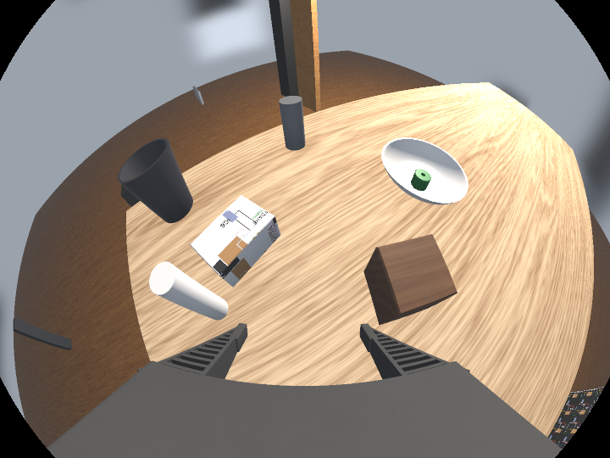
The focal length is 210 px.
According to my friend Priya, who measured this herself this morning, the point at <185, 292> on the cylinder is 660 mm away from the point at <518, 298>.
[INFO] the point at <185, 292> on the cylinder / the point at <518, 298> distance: 660 mm
